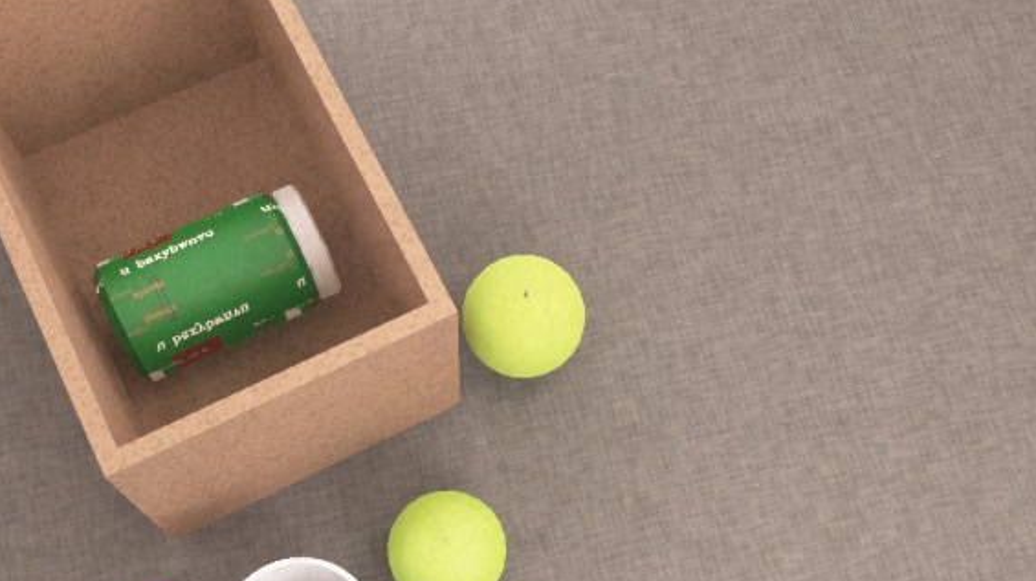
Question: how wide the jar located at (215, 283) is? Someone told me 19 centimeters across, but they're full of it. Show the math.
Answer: Distance from the camera: about 84.1 cm
Edges: (190, 224), (243, 340)
Span in the image = sqrt((243 - 190)^2 + (340 - 224)^2) = 128 px
Focal length: about 1360 px
Real span = distance from the camera * span in the image / focal length = 84.1 * 128 / 1360 = 7.9 cm
